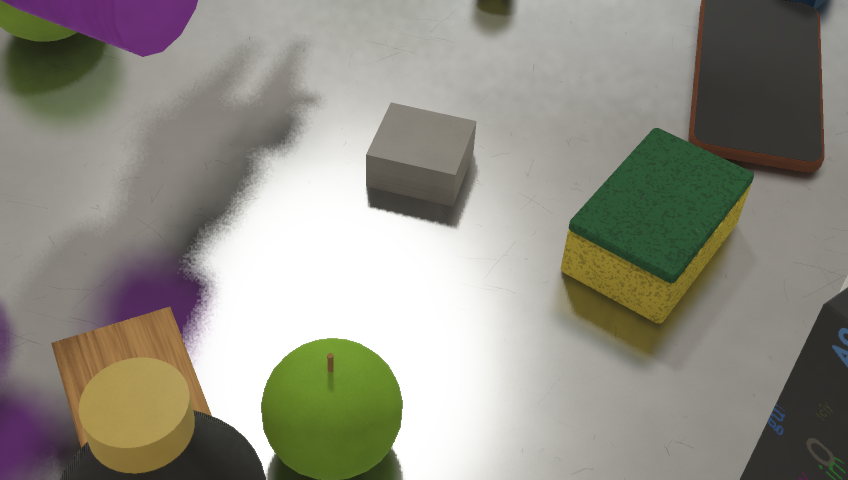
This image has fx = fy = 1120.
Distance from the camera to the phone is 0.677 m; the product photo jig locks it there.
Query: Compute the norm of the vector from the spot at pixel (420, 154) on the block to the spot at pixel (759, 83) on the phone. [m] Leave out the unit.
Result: 0.224
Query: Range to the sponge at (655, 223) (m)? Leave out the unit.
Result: 0.553
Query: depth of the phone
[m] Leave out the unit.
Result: 0.677
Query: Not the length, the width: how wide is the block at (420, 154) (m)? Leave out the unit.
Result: 0.054
